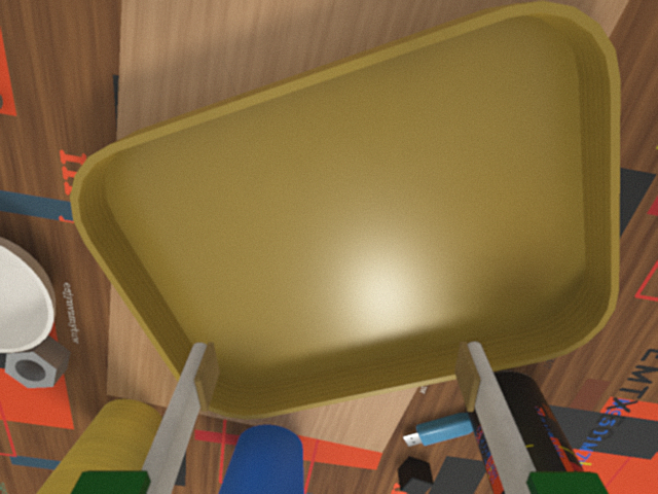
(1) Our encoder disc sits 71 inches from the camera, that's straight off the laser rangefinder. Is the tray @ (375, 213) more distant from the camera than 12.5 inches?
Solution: No
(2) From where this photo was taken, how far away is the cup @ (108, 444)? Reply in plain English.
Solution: Roughly 11.1 inches.
